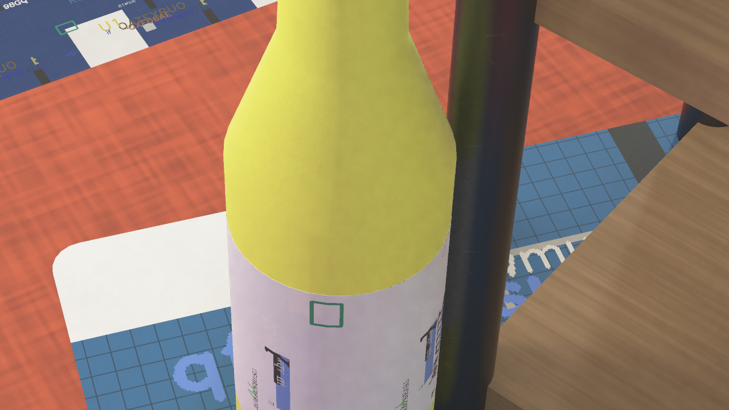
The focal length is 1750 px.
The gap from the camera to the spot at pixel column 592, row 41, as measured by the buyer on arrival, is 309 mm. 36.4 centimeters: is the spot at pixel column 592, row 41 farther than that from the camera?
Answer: no
